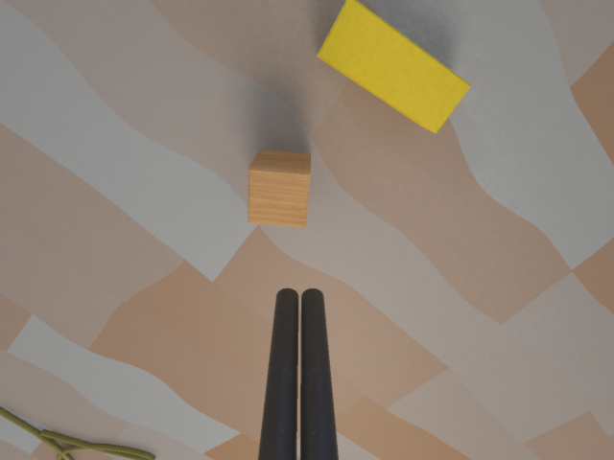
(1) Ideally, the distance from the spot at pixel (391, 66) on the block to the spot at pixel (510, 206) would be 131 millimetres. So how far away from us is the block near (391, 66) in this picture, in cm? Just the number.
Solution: 14.6
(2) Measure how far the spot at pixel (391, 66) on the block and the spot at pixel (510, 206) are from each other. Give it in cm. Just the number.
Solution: 12
